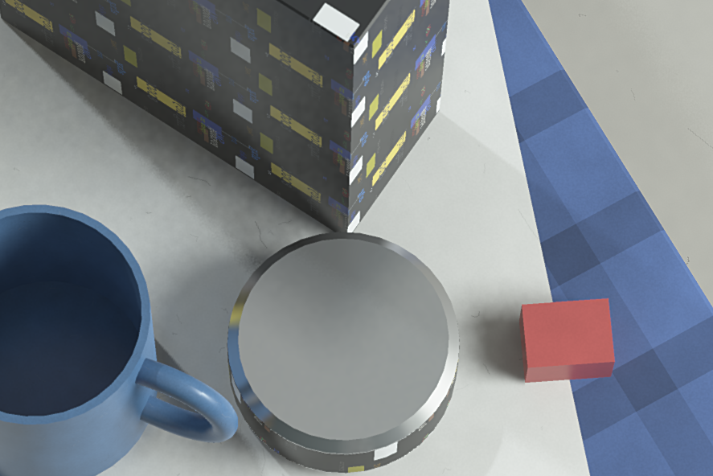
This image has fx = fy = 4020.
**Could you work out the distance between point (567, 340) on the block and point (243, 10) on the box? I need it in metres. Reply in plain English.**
Between point (567, 340) on the block and point (243, 10) on the box, the distance is 0.2 m.

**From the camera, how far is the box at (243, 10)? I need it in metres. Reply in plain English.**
The distance between the lens and the box at (243, 10) is 1.36 m.

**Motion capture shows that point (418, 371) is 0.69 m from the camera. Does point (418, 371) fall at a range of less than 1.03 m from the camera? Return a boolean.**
True

